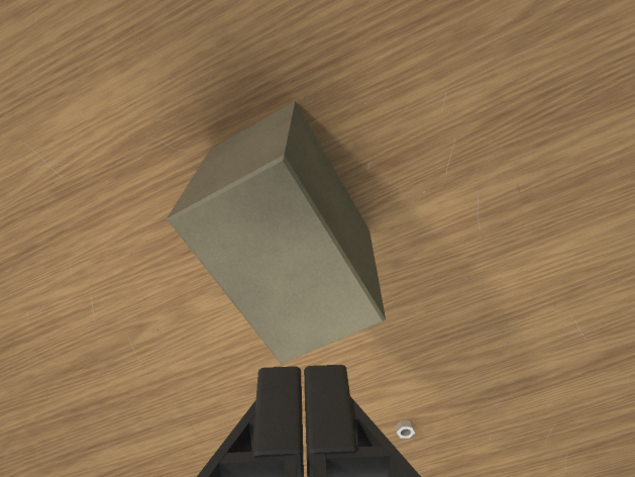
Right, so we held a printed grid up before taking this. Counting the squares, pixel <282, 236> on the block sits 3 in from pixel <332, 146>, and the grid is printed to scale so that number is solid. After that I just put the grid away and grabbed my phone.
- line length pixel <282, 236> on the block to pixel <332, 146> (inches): 3
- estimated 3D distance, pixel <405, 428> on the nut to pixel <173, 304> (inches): 6
